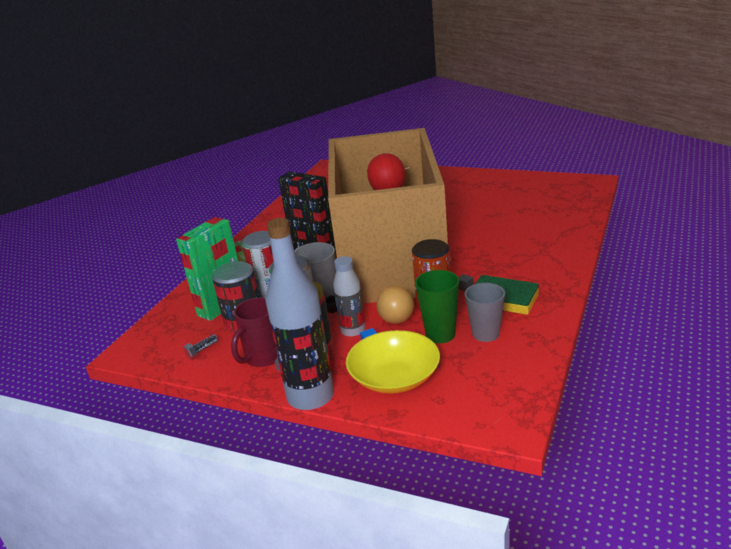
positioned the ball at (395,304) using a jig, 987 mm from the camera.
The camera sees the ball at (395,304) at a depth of 987 mm.
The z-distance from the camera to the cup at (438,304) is 928 mm.
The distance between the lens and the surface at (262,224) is 1354 mm.
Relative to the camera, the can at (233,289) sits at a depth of 1006 mm.
